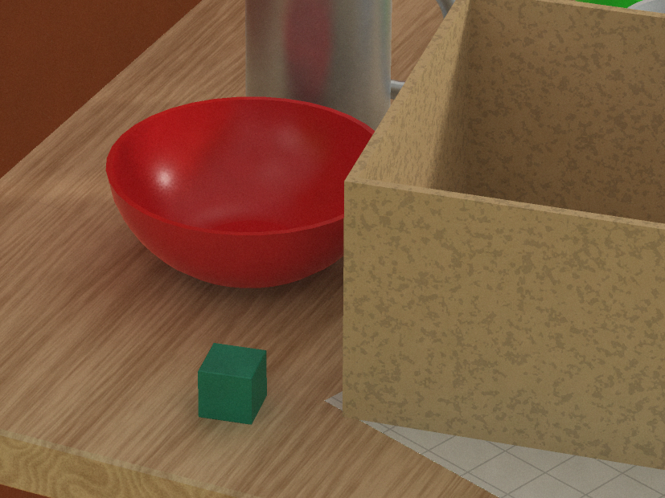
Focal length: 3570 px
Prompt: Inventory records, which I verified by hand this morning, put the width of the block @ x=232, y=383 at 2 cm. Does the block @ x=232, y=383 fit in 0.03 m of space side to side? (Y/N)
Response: Y

